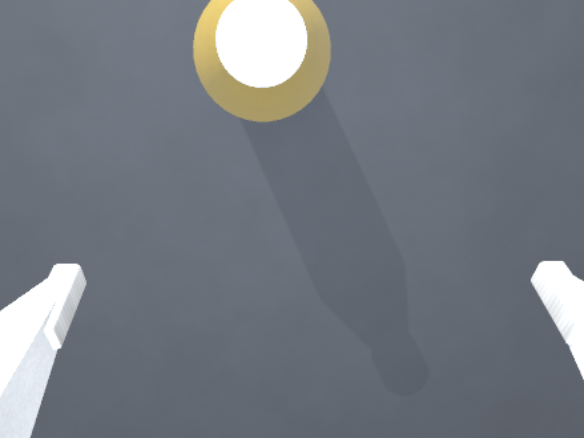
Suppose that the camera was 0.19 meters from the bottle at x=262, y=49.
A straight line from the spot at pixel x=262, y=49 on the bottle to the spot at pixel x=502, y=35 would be 0.305 meters long.
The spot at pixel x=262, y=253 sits 0.449 meters from the camera.
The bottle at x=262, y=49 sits 0.19 meters from the camera.
